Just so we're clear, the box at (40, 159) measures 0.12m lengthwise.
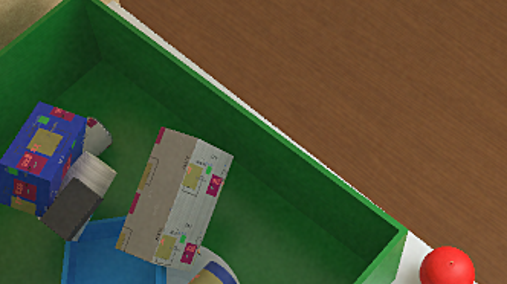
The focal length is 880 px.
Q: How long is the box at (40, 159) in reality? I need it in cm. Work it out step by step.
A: Physical span: about 12.0 cm (as stated)
There's nothing to calculate: the length is 12.0 cm.
